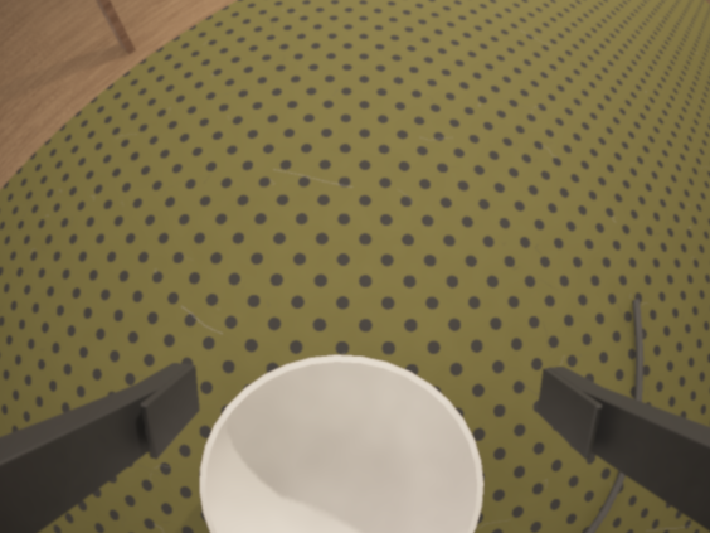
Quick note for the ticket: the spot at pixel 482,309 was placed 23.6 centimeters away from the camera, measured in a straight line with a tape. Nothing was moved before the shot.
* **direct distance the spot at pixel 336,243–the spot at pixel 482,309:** 10 centimeters
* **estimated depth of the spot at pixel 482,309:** 23.6 centimeters
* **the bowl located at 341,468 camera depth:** 20.3 centimeters
